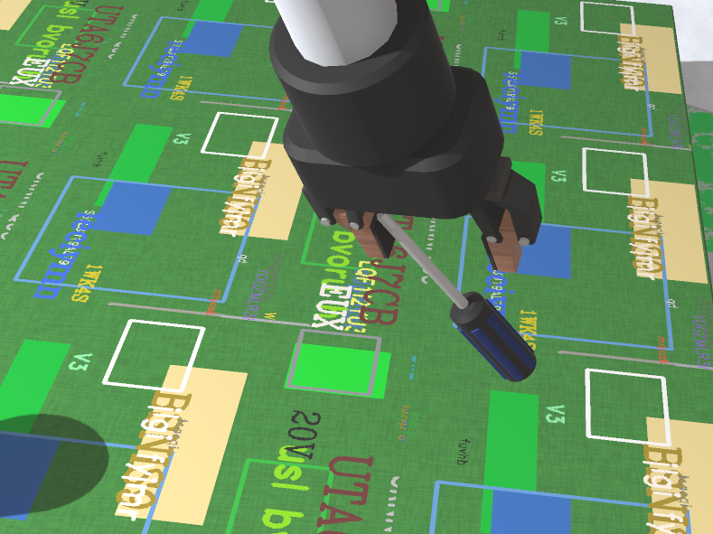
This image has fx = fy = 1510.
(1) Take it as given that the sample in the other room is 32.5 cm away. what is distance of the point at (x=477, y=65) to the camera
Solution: 139.8 cm
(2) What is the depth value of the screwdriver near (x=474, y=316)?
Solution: 74.2 cm
